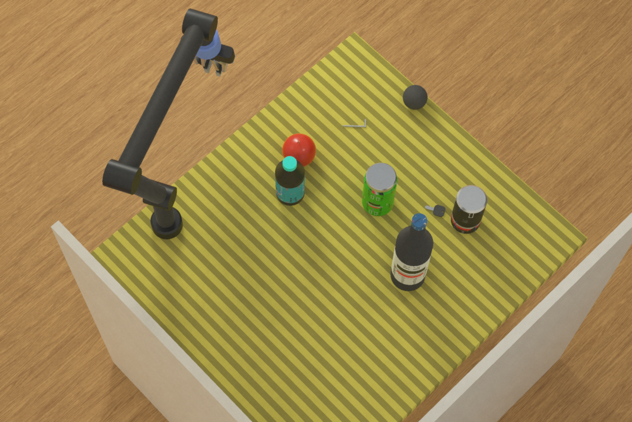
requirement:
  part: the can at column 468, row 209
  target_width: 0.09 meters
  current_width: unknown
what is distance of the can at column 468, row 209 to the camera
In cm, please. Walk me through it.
Actual size ≈ 6.4 cm
Endpoints: (454, 204), (483, 214)
Apparent size = sqrt((483 - 454)^2 + (214 - 204)^2) = 31 px
Focal length ≈ 1280 px
Distance from the camera = focal length * actual size / apparent size = 1280 * 6.4 / 31 = 264.3 cm
